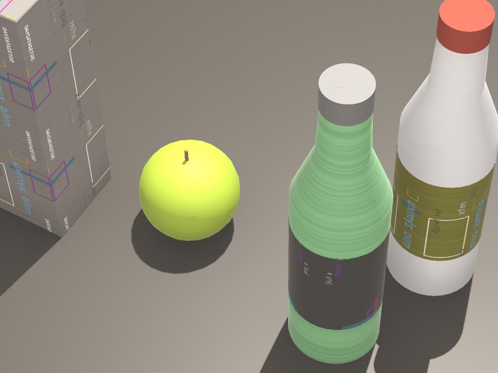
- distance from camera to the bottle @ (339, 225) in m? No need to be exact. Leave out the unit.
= 0.72
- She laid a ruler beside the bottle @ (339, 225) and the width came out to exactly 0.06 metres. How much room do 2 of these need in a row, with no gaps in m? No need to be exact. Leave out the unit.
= 0.12
